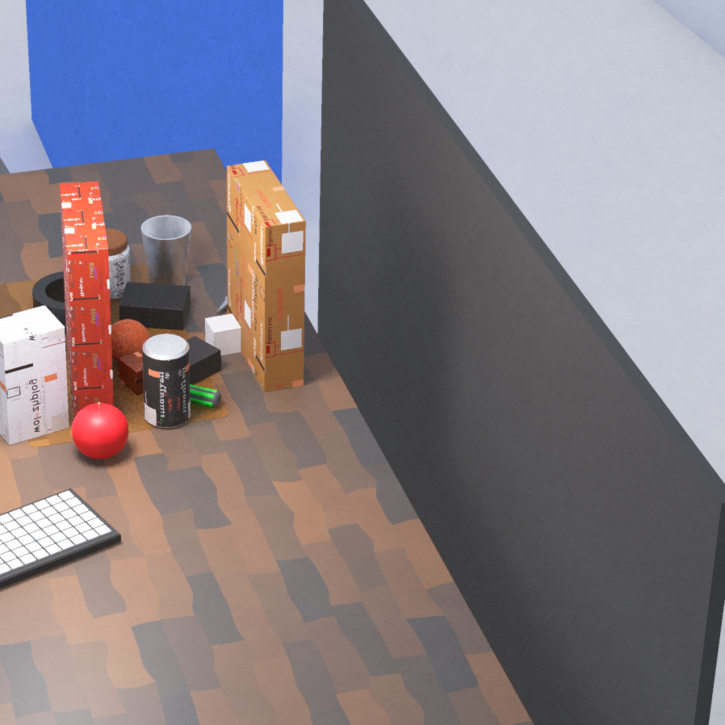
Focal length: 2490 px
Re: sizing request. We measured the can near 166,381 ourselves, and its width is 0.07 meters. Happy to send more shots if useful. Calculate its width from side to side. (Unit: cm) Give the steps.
Real size ≈ 7.0 cm (from the question)
Answer: 7.0 cm
